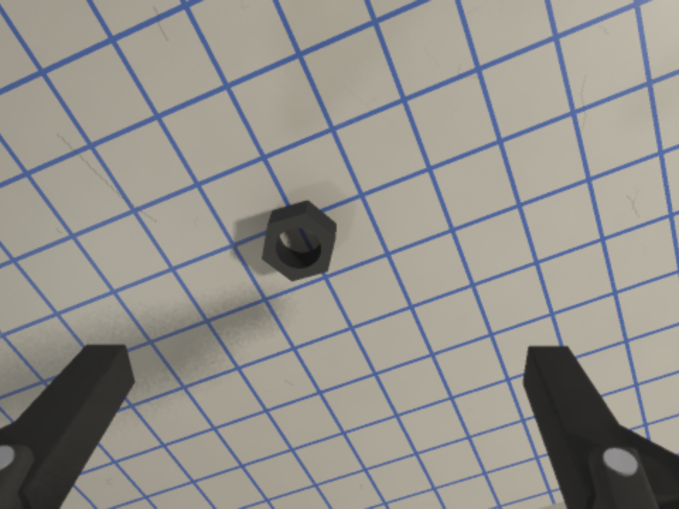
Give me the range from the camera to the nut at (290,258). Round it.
The camera is 16 cm from the nut at (290,258).
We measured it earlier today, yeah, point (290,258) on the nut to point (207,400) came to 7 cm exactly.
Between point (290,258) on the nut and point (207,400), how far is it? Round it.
7 cm
